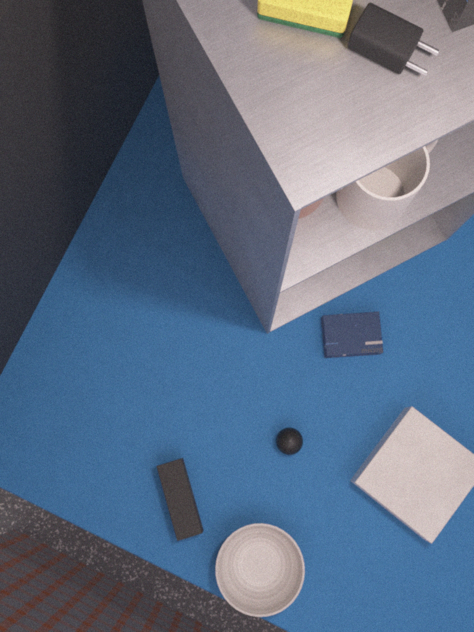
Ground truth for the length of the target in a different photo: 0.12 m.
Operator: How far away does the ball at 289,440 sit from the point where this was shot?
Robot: 1.077 m
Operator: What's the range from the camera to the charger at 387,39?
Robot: 0.525 m
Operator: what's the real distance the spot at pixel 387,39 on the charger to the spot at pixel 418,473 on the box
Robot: 0.713 m
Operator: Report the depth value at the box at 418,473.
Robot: 1.059 m
